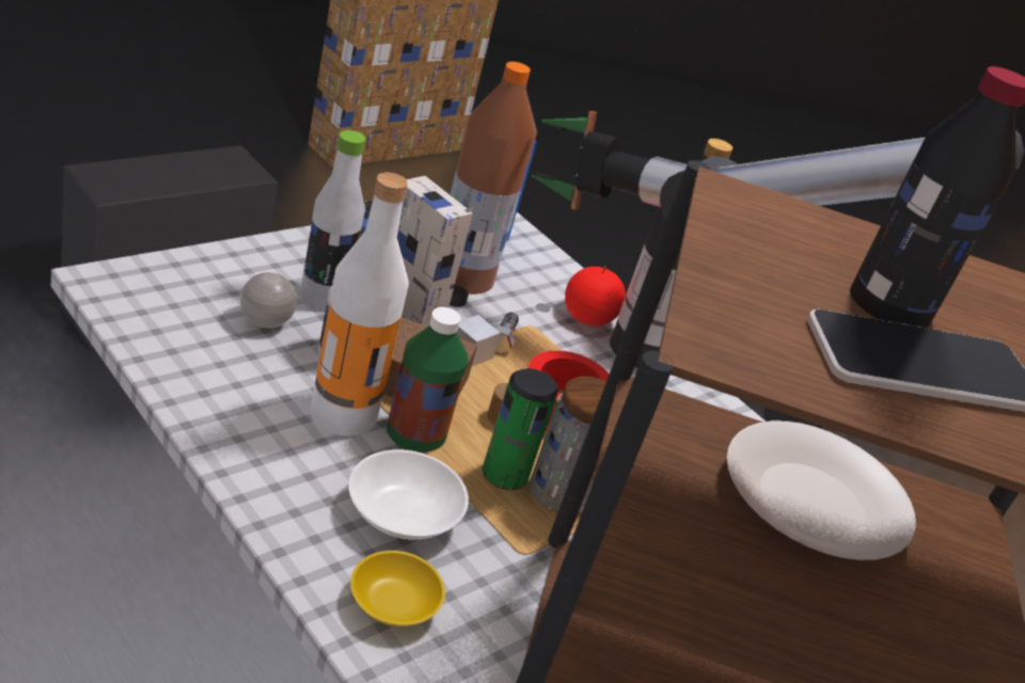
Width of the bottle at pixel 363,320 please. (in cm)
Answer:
about 7.3 cm
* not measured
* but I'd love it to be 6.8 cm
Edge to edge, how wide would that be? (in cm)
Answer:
about 7.3 cm
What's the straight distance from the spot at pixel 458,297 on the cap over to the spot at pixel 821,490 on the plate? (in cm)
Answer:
about 64.4 cm
